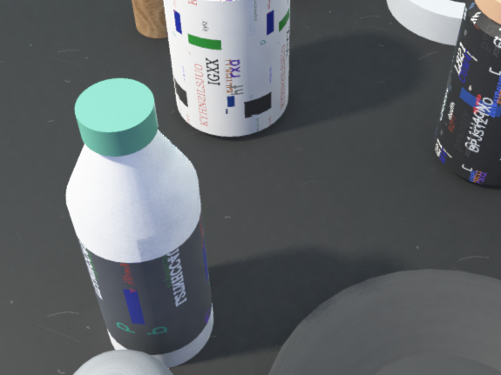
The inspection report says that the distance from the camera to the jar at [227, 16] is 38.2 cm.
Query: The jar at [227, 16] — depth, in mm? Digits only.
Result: 382
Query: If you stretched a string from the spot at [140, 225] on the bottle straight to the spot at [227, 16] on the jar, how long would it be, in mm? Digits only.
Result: 150
